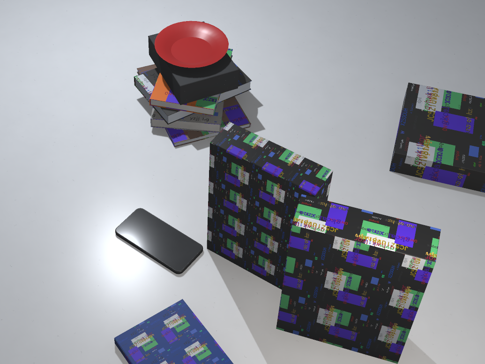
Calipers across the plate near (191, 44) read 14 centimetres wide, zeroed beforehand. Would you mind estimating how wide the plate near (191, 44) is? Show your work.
True size ≈ 14.0 cm (from the question)
Answer: 14.0 cm
